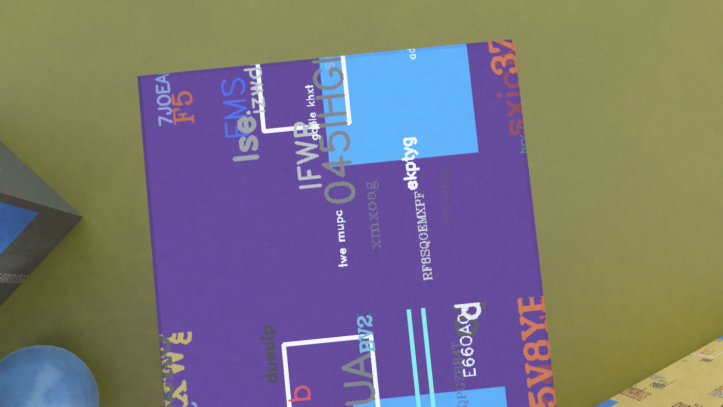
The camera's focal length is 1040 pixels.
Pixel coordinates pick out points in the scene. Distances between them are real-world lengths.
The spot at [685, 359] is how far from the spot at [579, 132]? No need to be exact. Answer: Around 9cm.
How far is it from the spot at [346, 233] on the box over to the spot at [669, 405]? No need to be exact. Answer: Straight line: 17cm.
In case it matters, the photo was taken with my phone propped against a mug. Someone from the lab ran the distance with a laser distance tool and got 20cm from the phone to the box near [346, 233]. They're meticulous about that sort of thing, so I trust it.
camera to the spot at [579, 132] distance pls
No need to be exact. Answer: The depth is 40cm.
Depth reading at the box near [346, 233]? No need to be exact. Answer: Based on your figure, 20cm.
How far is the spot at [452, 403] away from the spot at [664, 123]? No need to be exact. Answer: 24cm
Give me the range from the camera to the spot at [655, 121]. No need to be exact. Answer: 40cm.
